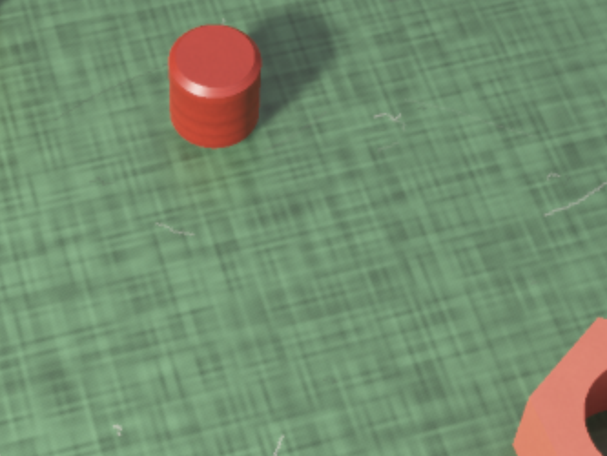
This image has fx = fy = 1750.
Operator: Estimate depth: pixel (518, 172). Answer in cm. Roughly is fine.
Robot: 37cm
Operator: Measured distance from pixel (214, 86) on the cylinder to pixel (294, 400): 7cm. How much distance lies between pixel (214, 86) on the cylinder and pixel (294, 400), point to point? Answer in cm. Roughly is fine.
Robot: 7cm
